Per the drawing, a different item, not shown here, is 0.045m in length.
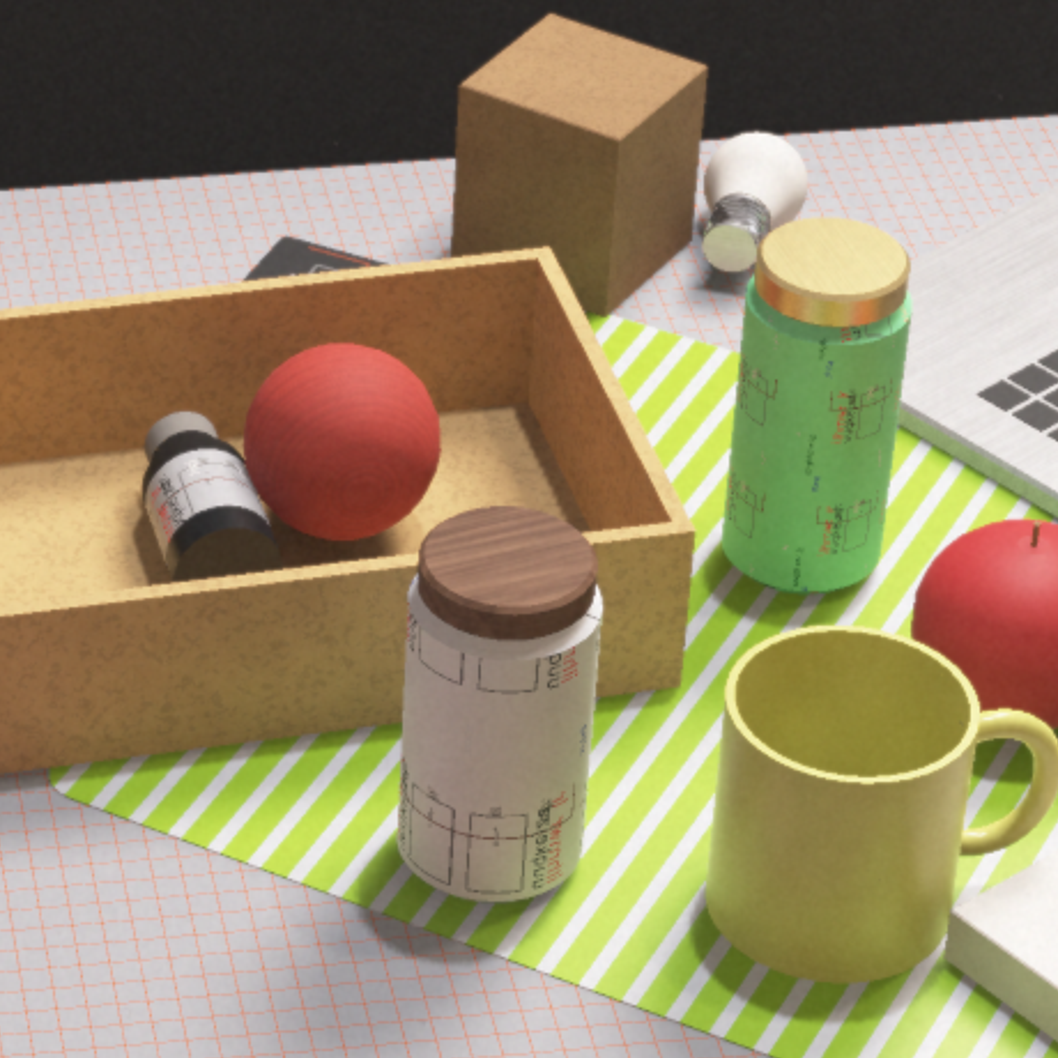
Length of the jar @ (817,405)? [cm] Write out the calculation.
Distance ~ 170.7 cm
Edges: (800, 591), (837, 220)
Apparent span = sqrt((837 - 800)**2 + (591 - 220)**2) = 373 px
Focal length ~ 4390 px
Real span = distance * apparent span / focal length = 170.7 * 373 / 4390 = 14.5 cm
